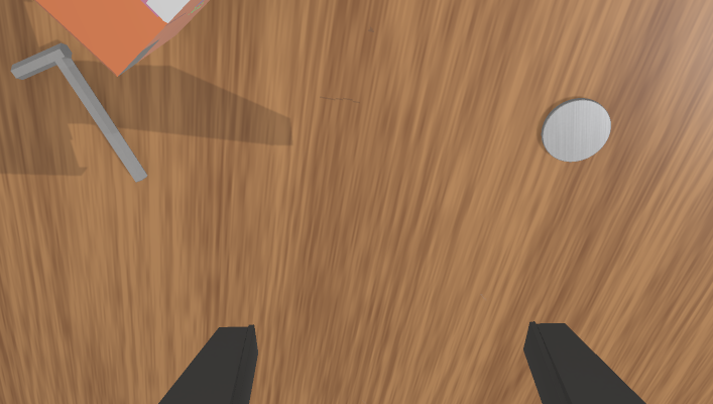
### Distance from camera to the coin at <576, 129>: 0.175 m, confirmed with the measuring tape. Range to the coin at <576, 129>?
0.175 m.

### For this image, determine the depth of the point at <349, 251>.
0.205 m.

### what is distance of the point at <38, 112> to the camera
0.182 m.

